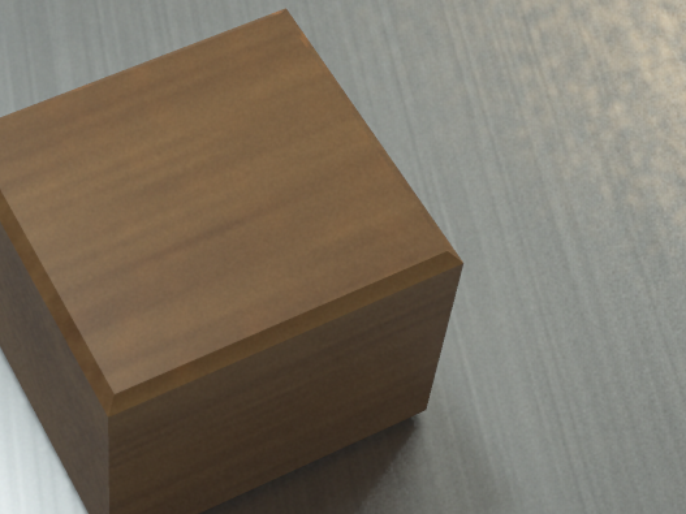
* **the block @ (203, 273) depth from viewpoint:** 8 inches
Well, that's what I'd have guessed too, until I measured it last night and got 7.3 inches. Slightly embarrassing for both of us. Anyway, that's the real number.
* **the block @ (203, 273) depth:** 7.3 inches
